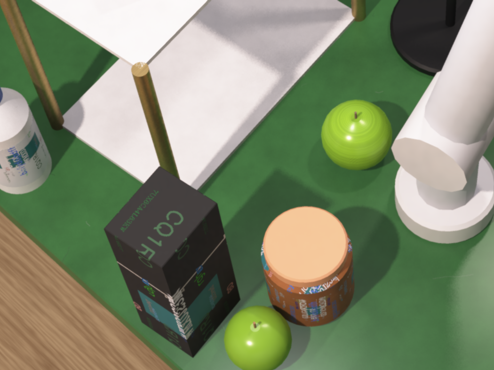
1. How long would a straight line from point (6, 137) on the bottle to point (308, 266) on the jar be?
They're about 33.4 centimetres apart.
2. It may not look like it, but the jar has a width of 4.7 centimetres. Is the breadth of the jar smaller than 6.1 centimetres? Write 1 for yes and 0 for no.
1
